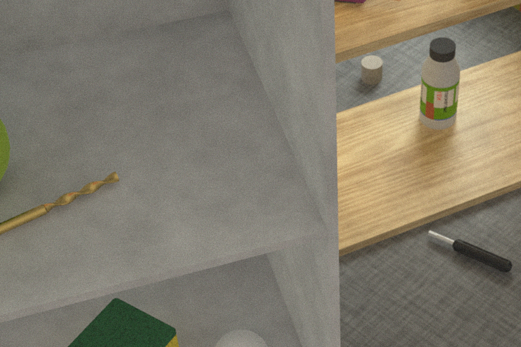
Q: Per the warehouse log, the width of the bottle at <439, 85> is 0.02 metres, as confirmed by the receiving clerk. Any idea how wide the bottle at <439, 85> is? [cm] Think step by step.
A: Physical span = 2.0 cm (from the question)
Answer: 2.0 cm
